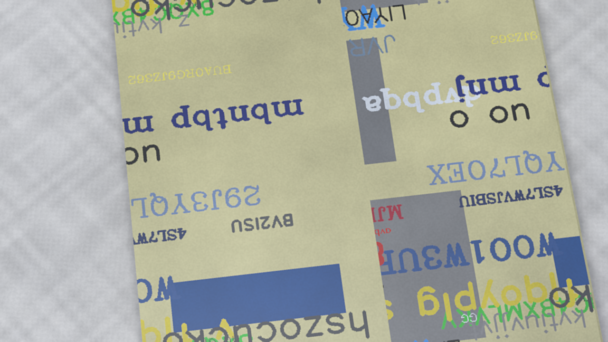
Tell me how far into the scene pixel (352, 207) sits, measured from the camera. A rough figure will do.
The depth is 75 cm.
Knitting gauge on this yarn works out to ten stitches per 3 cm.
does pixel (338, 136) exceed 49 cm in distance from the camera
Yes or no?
yes
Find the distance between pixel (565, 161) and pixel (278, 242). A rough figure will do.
I'd say 12 cm.
